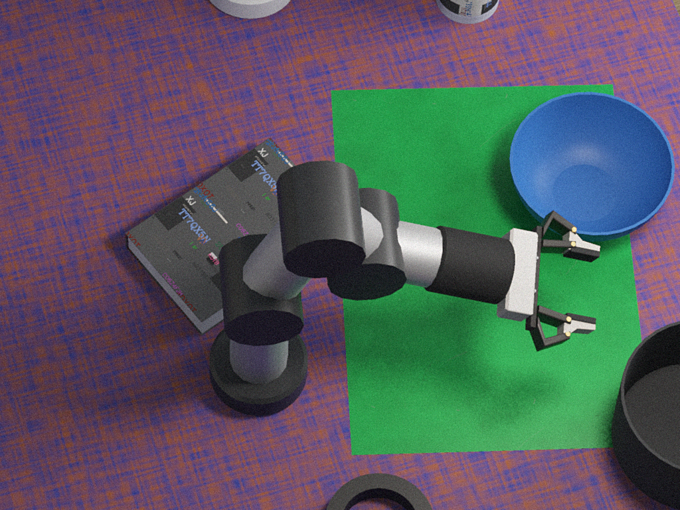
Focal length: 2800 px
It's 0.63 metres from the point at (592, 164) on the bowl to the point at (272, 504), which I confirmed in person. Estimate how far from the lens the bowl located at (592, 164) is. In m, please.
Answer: 3.61 metres.
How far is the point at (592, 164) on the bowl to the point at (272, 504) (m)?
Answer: 0.63 metres.
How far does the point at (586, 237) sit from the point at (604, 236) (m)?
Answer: 0.02 metres.
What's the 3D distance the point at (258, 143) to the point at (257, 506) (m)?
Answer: 0.51 metres.
